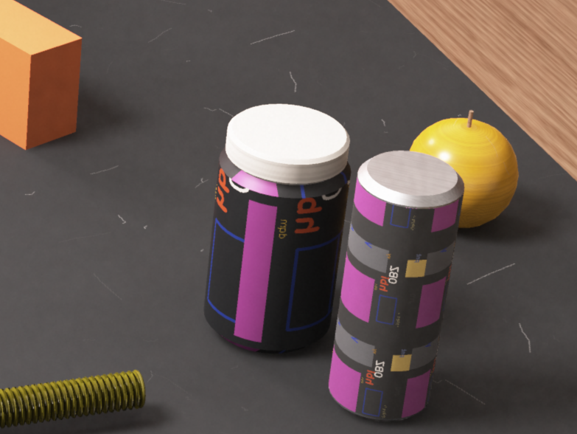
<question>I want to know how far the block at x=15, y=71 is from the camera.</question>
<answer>134.3 centimetres from the camera.</answer>
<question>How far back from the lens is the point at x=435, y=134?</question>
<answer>Somewhere near 131 centimetres.</answer>
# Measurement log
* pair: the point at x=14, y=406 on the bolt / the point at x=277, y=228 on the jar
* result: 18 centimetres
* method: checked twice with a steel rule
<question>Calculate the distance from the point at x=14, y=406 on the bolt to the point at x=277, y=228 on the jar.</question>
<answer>According to the information above, 18 centimetres.</answer>
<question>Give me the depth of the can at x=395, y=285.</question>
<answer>Depth: 121.3 centimetres.</answer>
